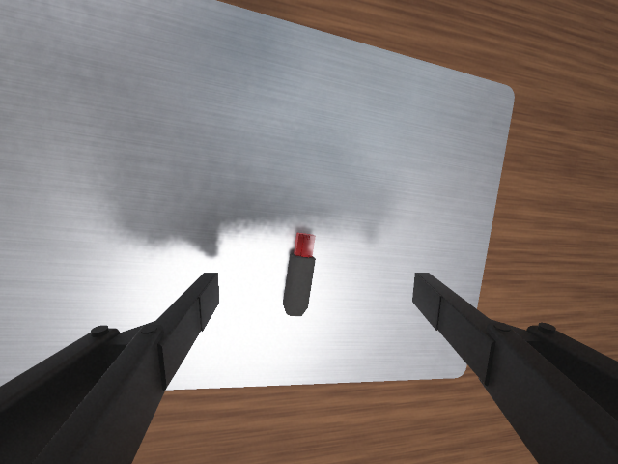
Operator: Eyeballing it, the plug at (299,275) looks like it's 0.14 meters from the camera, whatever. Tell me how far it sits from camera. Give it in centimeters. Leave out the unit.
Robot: 19.3
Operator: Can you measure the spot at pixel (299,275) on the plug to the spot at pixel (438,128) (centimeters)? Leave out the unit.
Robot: 15.2
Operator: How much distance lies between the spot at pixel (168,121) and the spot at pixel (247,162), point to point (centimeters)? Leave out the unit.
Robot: 5.1
